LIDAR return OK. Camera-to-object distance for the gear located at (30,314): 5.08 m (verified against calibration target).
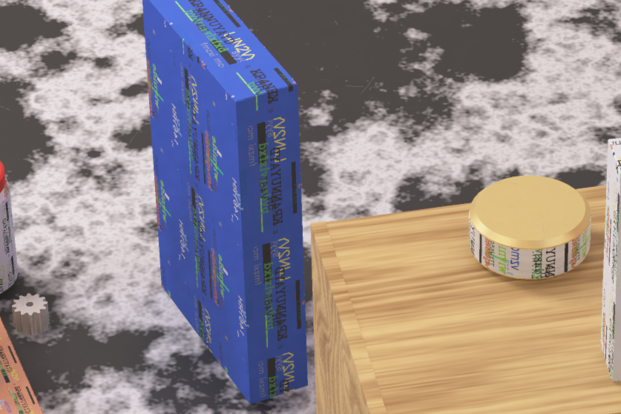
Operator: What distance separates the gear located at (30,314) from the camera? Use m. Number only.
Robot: 5.08
